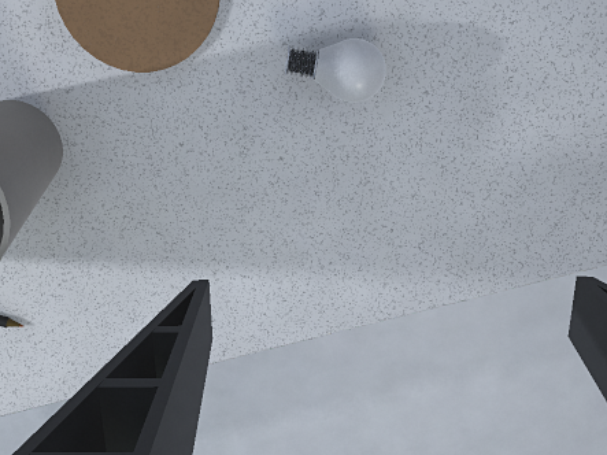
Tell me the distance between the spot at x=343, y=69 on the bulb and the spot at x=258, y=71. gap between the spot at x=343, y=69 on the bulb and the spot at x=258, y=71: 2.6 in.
The 3D distance between the spot at x=343, y=69 on the bulb and the spot at x=258, y=71 comes to 2.6 in.

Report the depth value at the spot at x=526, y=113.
The camera is separated from the spot at x=526, y=113 by 17.4 in.

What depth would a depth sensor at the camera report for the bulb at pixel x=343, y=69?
The depth of the bulb at pixel x=343, y=69 is 15.5 in.

